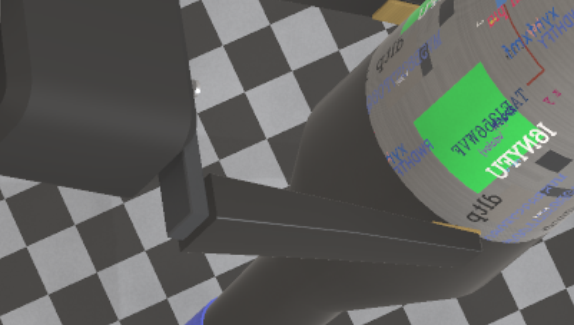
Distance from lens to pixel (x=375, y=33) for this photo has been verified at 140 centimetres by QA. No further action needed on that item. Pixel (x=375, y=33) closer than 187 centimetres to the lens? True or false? True.
